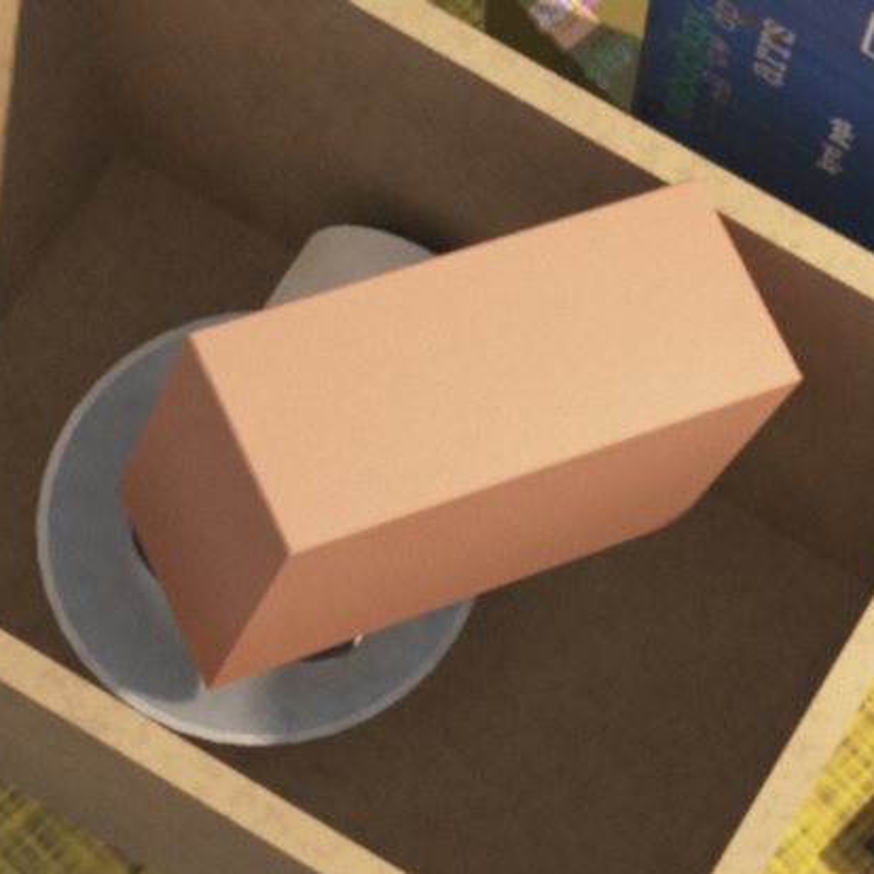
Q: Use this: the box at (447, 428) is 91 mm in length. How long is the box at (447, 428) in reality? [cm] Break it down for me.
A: Actual size ≈ 9.1 cm (given)
No estimate is needed, so the answer is 9.1 cm.
